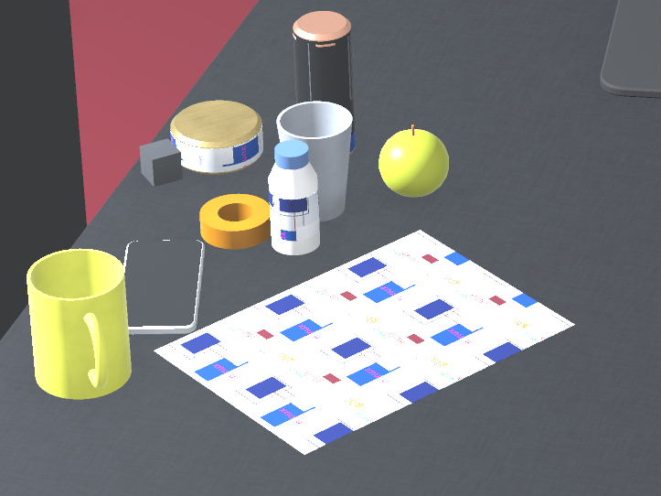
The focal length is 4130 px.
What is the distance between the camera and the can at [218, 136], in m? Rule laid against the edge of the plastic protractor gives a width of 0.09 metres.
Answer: 3.79
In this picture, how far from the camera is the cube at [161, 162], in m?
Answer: 3.77
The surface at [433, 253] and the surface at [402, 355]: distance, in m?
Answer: 0.17
